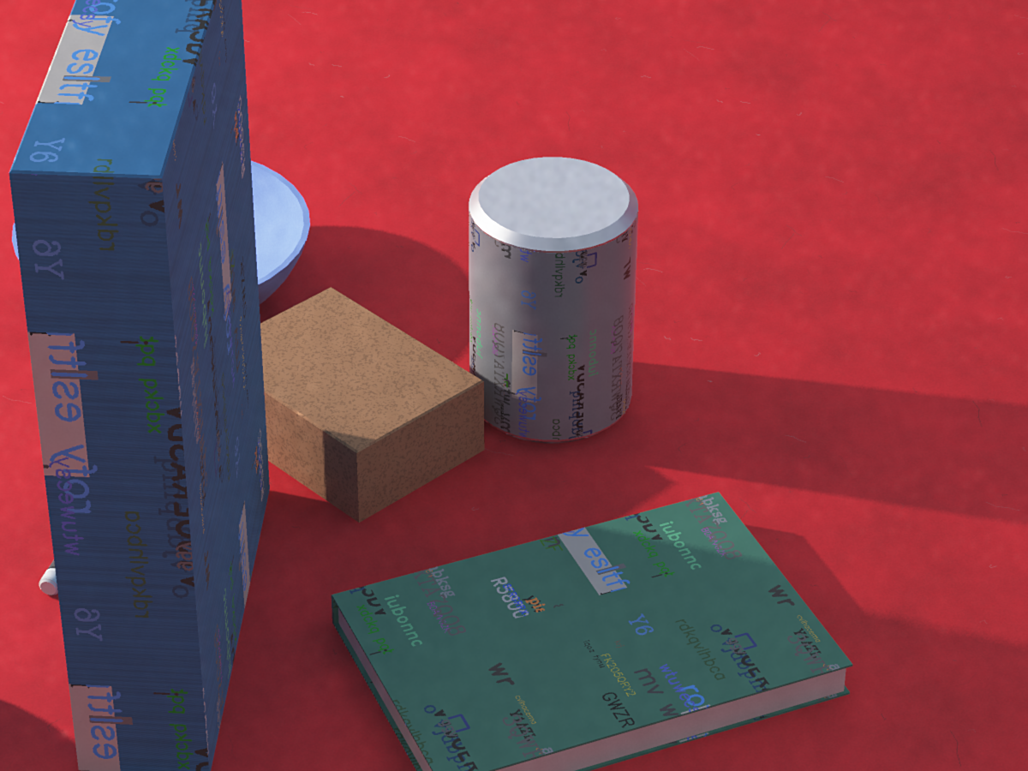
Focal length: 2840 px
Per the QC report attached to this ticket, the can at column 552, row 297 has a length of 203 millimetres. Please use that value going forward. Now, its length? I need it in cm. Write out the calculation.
Physical span = 20.3 cm (from the question)
No estimate is needed, so the answer is 20.3 cm.
